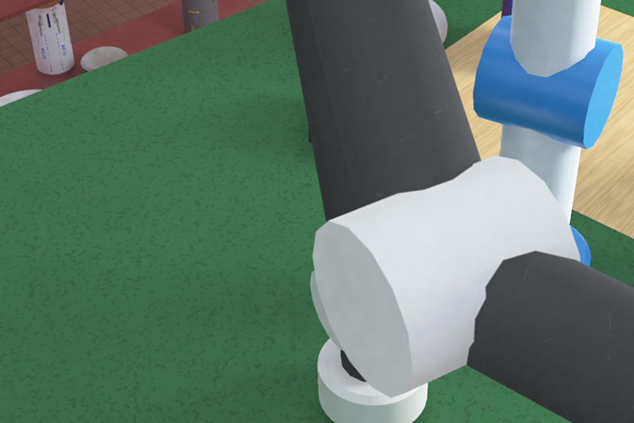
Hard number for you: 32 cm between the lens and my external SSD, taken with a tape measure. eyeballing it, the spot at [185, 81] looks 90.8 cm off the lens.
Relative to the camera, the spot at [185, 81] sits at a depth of 104.2 cm.
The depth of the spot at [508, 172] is 33.5 cm.
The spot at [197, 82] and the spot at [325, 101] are 42.9 cm apart.
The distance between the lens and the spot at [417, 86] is 35.8 cm.
